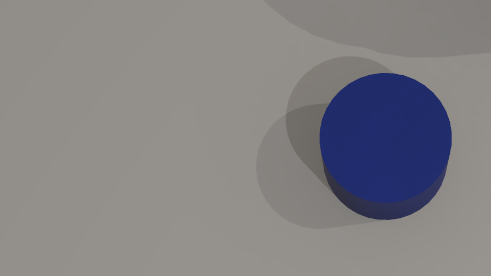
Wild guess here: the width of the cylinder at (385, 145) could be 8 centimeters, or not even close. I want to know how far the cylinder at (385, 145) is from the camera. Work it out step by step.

Actual size ≈ 3.3 cm
Edge pixels: (321, 156), (451, 136)
Size in the image = √((451 − 321)² + (156 − 136)²) = 132 px
Focal length ≈ 1700 px
Depth = focal length × actual size ÷ size in the image = 1700 × 3.3 ÷ 132 = 42.5 cm
